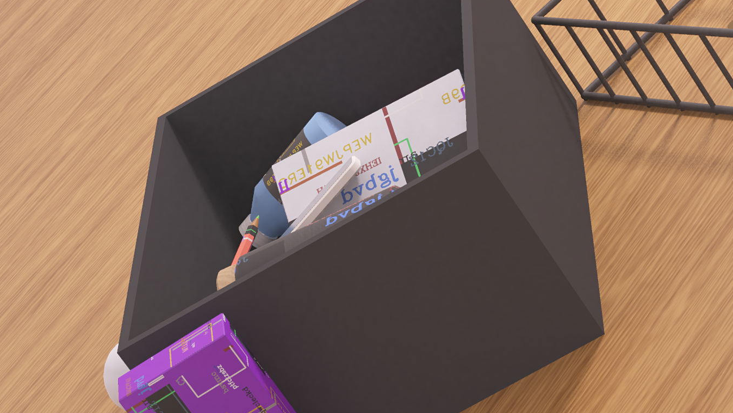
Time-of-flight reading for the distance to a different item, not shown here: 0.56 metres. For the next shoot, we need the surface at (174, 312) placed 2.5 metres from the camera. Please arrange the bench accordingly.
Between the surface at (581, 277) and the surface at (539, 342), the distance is 0.06 metres.
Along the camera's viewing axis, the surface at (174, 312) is 2.3 metres out.
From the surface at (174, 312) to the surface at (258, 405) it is 0.2 metres.
